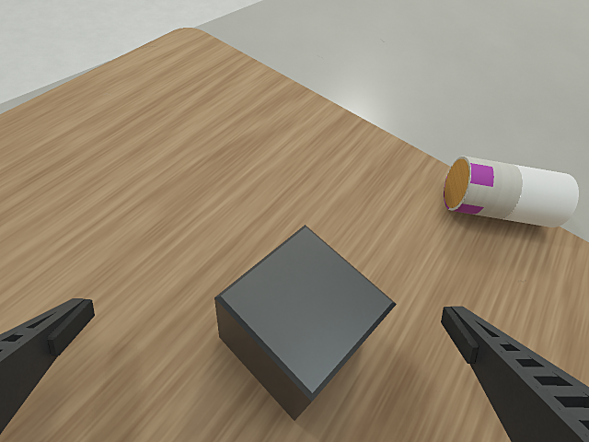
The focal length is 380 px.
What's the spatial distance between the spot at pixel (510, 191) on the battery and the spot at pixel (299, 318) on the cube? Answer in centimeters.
11.8
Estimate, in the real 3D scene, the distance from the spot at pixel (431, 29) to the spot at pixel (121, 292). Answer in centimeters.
28.4
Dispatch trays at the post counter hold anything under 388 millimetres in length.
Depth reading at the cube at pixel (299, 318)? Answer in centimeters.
10.5
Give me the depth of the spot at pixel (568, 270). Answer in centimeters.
17.3
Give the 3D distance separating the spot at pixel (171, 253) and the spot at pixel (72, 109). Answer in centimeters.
10.2
